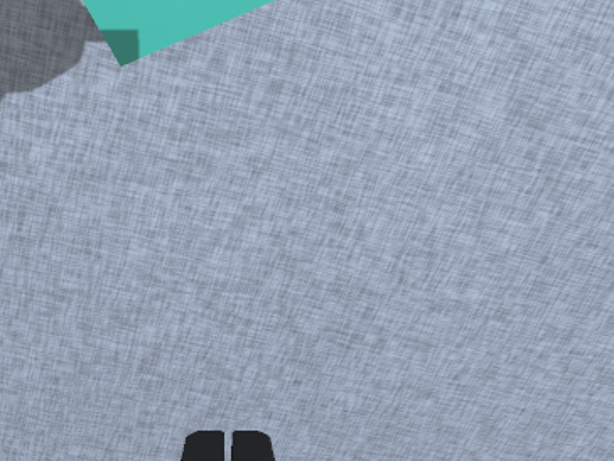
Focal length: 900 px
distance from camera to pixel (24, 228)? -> 44.7 cm
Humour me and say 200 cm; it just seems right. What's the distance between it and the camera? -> 44.7 cm
